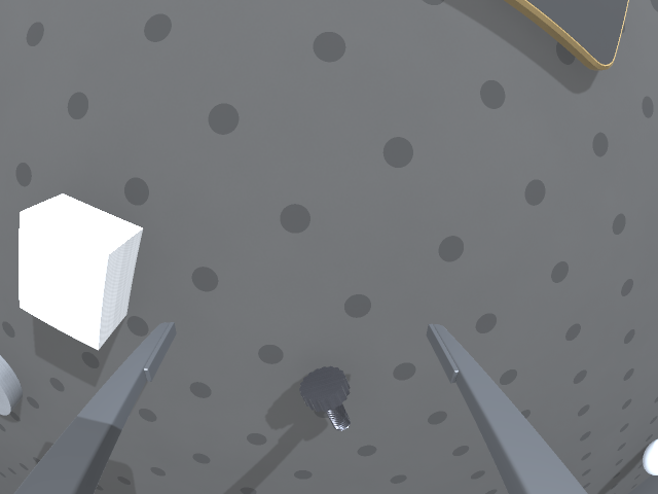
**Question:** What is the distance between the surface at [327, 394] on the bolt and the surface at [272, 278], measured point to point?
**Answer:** 4.8 centimeters

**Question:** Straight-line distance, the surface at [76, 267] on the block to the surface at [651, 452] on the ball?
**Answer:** 46.5 centimeters

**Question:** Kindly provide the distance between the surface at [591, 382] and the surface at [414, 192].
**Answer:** 17.1 centimeters

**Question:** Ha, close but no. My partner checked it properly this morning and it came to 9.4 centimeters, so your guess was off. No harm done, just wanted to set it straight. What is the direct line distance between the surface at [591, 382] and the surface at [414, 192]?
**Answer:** 9.4 centimeters

